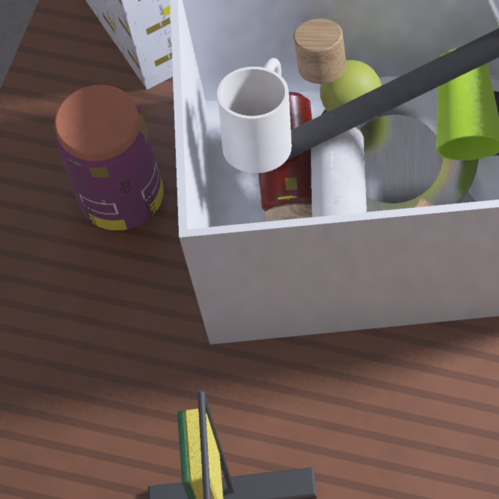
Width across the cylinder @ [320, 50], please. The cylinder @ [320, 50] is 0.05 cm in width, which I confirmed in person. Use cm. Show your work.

0.05 cm can't be right, so I'll go by the picture.
Distance ~ 180.9 cm
Edges: (296, 54), (344, 47)
Size in pixels = sqrt((344 - 296)**2 + (54 - 47)**2) = 49 px
Focal length ~ 1820 px
True size = distance * size in pixels / focal length = 180.9 * 49 / 1820 = 4.9 cm
